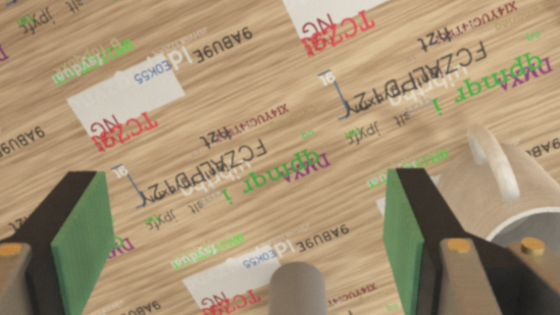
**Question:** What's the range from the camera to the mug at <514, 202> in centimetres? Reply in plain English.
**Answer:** Its depth is about 34.3 centimetres.

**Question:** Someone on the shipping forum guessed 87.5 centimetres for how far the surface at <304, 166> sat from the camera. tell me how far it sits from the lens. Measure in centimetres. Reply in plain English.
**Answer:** 42.9 centimetres from the camera.

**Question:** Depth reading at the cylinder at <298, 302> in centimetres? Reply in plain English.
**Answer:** Around 41.3 centimetres.

